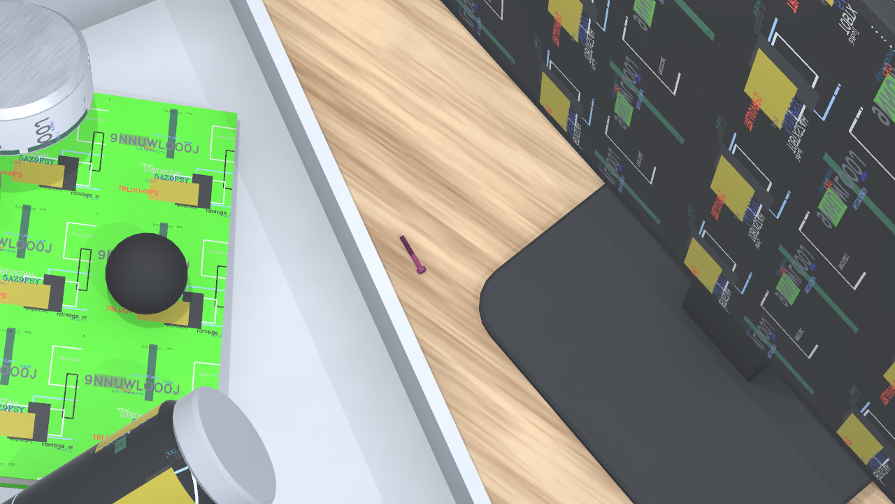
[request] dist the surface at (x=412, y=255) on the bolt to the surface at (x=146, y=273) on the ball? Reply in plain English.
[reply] Going straight from the surface at (x=412, y=255) on the bolt to the surface at (x=146, y=273) on the ball covers 6.5 in.
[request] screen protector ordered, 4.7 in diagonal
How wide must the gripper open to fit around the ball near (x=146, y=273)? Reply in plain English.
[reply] The physical width of the ball near (x=146, y=273) comes out to 1.6 in.
